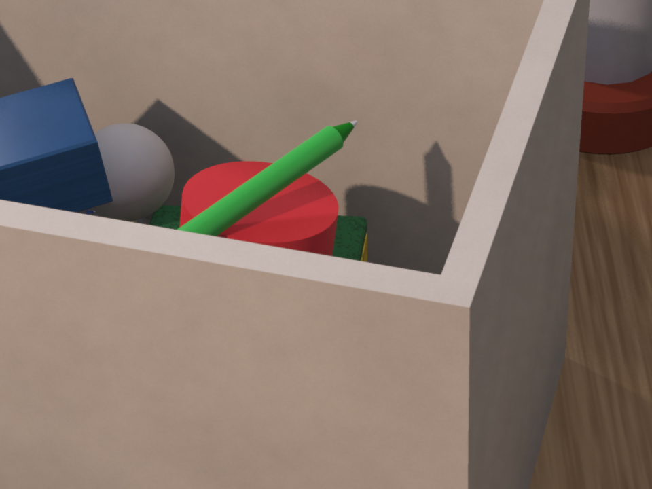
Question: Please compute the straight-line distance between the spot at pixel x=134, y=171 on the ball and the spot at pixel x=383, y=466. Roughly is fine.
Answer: My estimate is 21 cm.

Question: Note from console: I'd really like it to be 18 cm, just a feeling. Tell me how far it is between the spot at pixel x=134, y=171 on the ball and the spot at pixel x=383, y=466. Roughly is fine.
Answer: Just about 21 cm.

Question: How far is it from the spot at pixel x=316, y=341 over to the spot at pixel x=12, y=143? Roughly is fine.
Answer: Somewhere around 20 cm.

